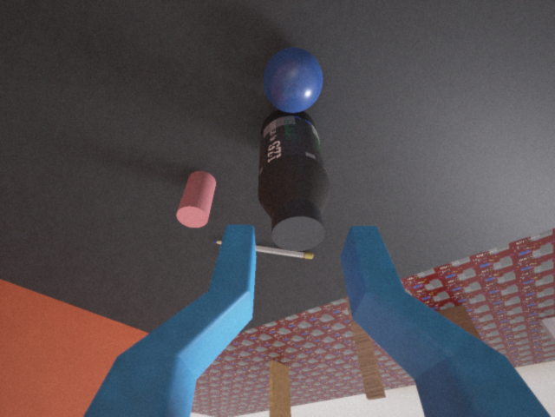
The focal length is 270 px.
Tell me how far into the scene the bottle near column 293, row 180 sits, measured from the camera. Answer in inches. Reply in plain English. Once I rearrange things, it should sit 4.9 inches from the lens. Looks like 6.3 inches.
